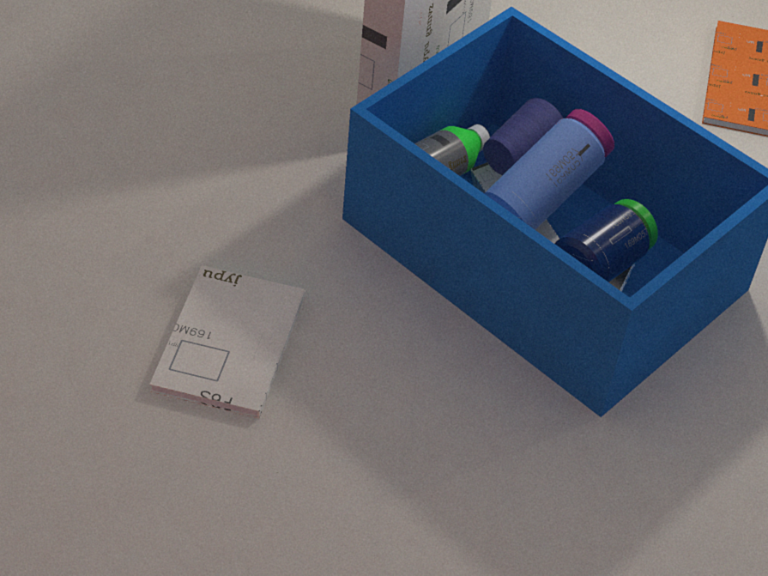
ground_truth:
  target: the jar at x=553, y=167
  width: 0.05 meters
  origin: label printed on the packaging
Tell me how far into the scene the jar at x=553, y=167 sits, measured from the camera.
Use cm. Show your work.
Real span = 5.0 cm, as given
Edge pixels: (532, 146), (574, 190)
Span in pixels = sqrt((574 - 532)^2 + (190 - 146)^2) = 61 px
Focal length ≈ 1560 px
Distance = focal length * real span / span in pixels = 1560 * 5.0 / 61 = 127.9 cm
